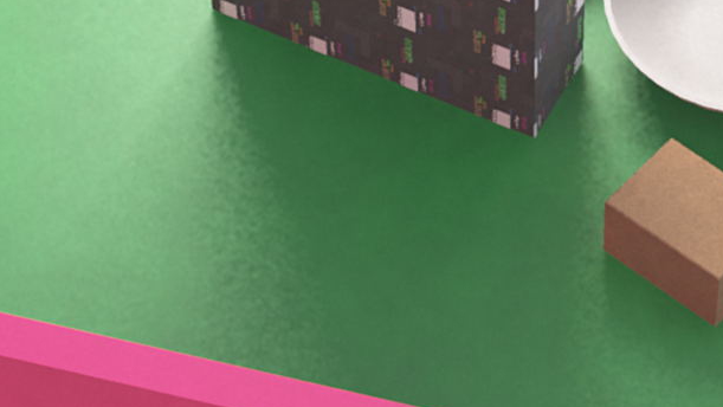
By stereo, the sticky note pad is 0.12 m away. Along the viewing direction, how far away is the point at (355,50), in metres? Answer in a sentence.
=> I'd say 1.75 m.
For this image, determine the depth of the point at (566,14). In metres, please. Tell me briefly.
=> Estimated at 1.7 m.
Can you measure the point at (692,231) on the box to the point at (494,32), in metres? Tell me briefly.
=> About 0.14 m, straight-line.
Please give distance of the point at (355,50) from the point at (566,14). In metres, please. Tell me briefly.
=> About 0.12 m.
